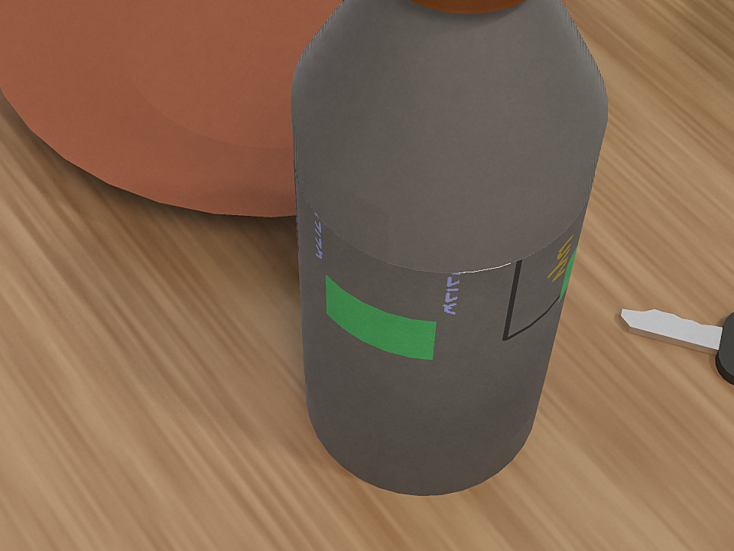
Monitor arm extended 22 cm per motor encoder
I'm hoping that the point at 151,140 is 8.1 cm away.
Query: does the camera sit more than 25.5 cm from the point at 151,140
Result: Yes.
